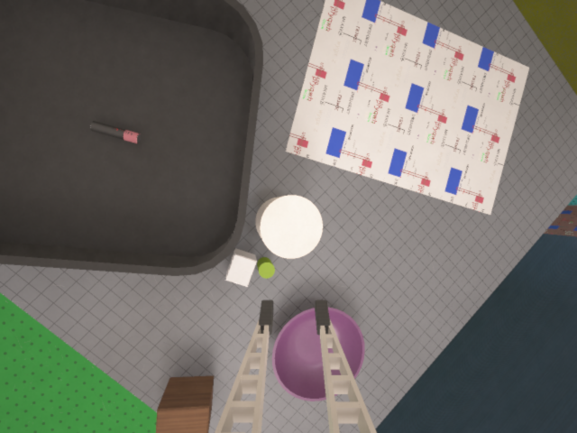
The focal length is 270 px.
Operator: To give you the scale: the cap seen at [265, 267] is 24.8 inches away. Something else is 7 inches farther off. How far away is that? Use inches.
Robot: 31.8 inches
